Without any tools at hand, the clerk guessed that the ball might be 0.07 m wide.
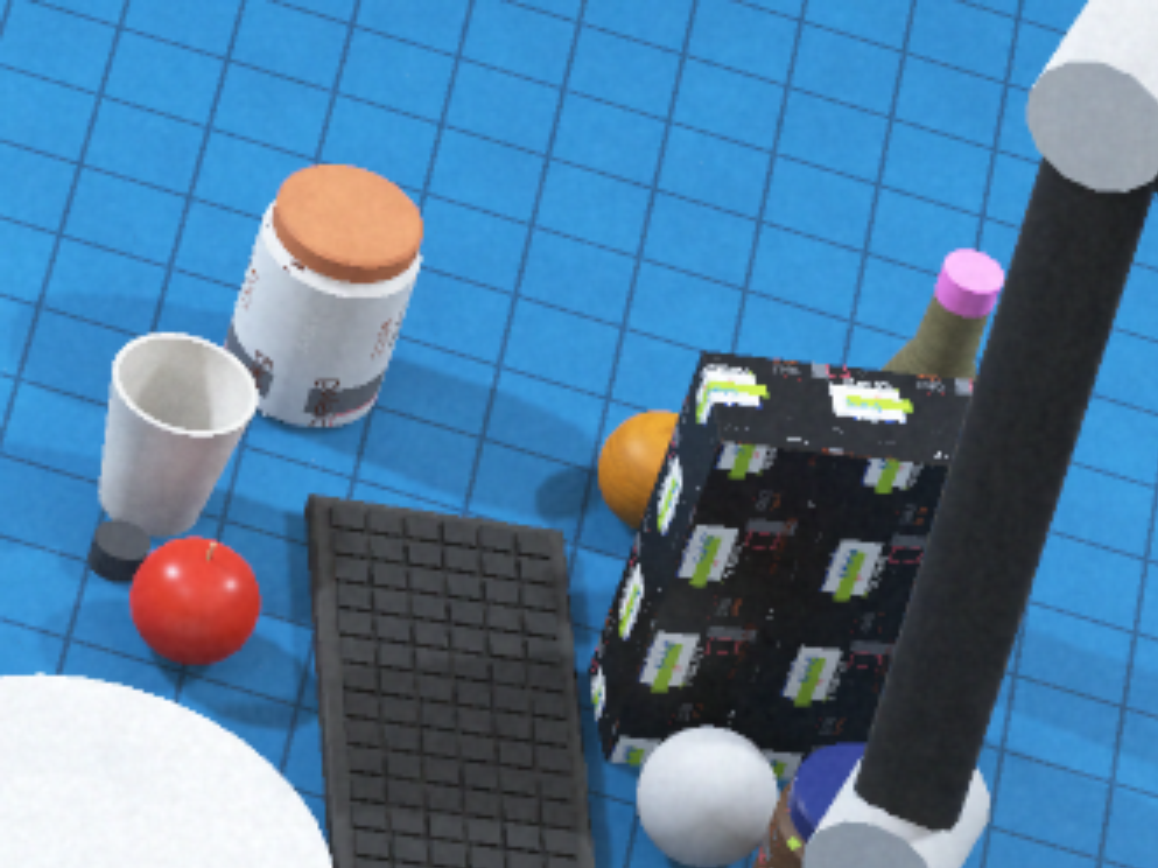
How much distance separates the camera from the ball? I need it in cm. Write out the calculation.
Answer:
Actual size ≈ 6.6 cm
Edge pixels: (638, 798), (774, 798)
Apparent size = 774 − 638 = 136 px
Focal length ≈ 9890 px
Distance from the camera = focal length × actual size ÷ apparent size = 9890 × 6.6 ÷ 136 = 480.0 cm
